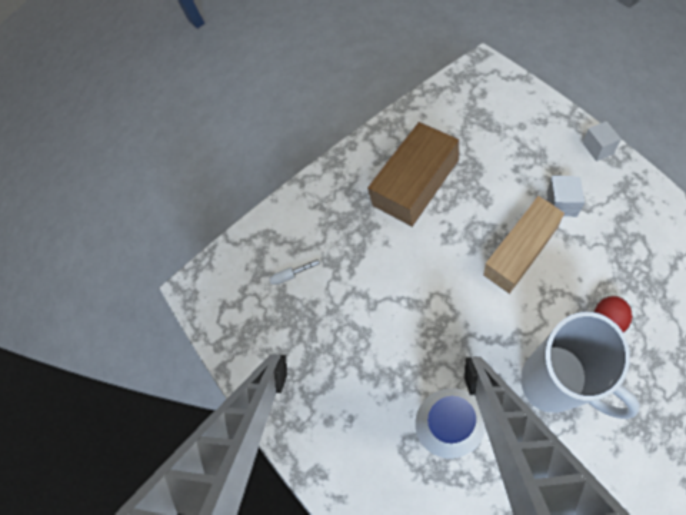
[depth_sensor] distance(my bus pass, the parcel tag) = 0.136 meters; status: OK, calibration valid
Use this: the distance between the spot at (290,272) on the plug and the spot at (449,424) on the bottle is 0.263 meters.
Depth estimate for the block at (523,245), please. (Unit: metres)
0.416 meters

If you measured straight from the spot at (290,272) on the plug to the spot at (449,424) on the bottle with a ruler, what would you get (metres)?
0.263 meters

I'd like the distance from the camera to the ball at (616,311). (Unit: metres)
0.363 meters

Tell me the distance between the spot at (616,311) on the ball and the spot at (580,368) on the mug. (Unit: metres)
0.065 meters

